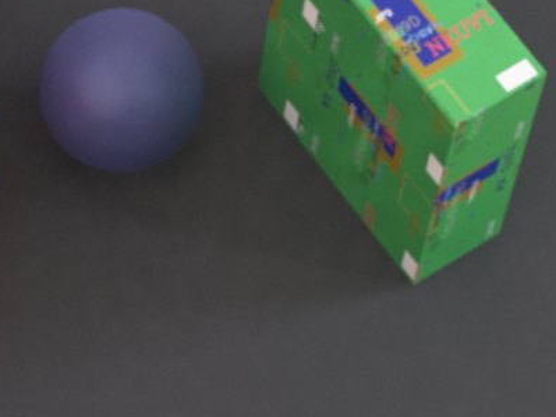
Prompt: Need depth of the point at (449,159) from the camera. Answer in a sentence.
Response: The camera sees the point at (449,159) at a depth of 98.5cm.

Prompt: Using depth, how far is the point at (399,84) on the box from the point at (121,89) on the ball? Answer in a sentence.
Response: In the real scene, the point at (399,84) on the box and the point at (121,89) on the ball are separated by 7.7cm, point to point.

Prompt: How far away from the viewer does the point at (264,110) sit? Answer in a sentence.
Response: Measured from the camera, the point at (264,110) is 106.5cm away.

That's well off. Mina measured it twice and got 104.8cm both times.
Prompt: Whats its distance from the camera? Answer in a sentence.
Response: The range from the camera to the point at (264,110) is 104.8cm.

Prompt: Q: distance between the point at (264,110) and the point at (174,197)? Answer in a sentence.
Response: The direct distance between the point at (264,110) and the point at (174,197) works out to 3.5cm.

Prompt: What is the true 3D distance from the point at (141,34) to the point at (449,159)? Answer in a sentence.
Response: A string stretched from the point at (141,34) to the point at (449,159) would measure 9.1cm.

